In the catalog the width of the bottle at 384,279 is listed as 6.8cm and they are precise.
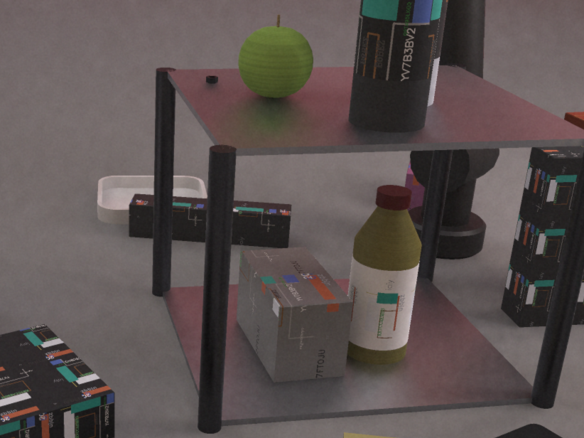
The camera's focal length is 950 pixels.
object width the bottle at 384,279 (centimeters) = 6.8
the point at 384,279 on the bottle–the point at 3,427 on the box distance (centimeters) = 44.2
